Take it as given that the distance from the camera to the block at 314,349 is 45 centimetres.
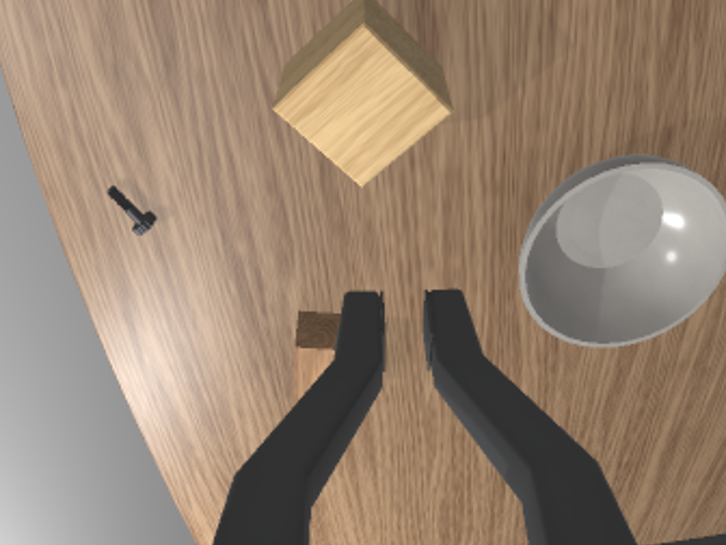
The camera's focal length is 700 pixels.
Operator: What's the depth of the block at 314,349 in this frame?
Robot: 45 centimetres
